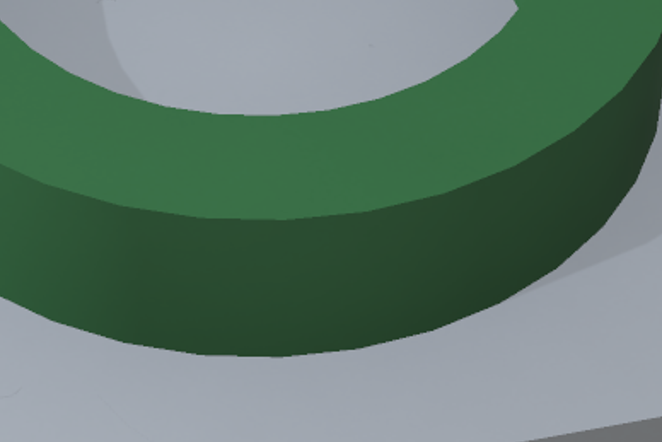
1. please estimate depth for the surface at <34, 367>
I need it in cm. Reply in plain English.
The surface at <34, 367> has a depth from the camera of 34.9 cm.
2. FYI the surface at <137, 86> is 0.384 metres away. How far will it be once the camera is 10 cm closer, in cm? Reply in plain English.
That comes to 28.4 cm.
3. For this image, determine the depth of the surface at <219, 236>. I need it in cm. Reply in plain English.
Along the camera's viewing axis, the surface at <219, 236> is 33.6 cm out.
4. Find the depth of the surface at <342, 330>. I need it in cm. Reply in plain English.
The depth of the surface at <342, 330> is 34.9 cm.
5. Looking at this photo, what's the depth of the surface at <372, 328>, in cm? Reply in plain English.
The surface at <372, 328> is at a depth of 35.1 cm.
